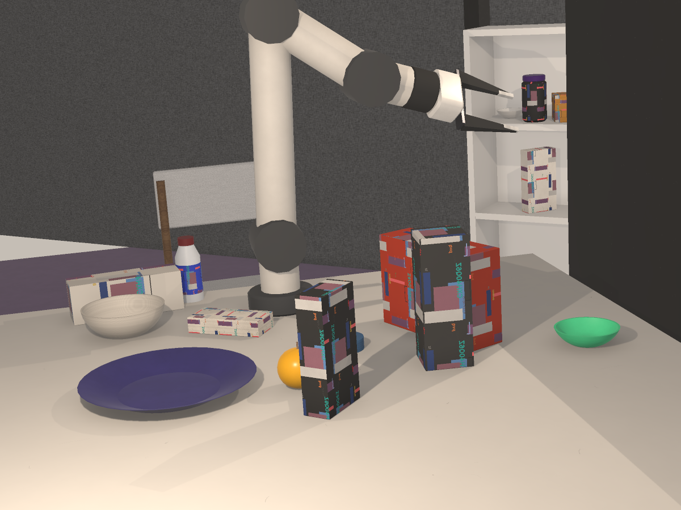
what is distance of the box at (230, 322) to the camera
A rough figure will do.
1.8 m

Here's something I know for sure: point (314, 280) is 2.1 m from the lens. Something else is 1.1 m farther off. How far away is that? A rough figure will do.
3.2 m

